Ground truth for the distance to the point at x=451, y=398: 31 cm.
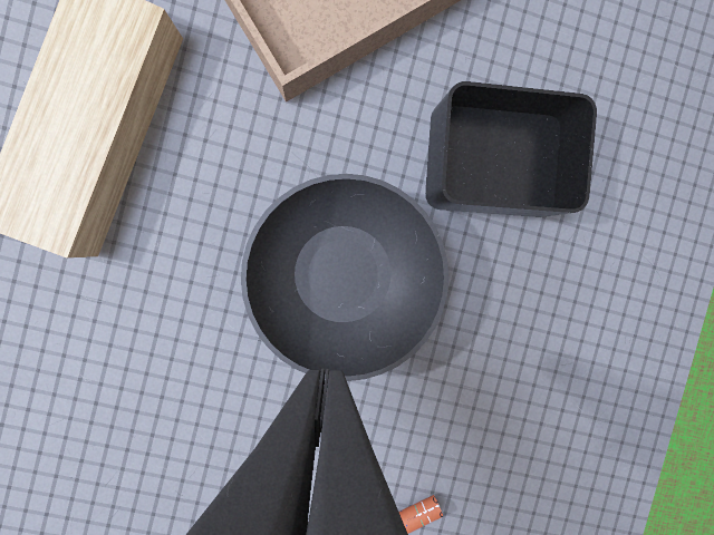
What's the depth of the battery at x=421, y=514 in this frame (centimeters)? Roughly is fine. 30 cm
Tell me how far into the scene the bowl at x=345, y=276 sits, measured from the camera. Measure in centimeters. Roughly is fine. 29 cm
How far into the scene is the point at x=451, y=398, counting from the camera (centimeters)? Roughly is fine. 31 cm
